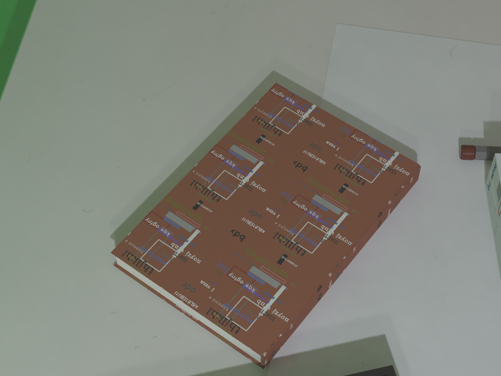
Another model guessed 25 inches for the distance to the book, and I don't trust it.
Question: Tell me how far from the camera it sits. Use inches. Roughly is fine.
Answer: 27 inches

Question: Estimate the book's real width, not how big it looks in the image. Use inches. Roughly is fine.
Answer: 5 inches

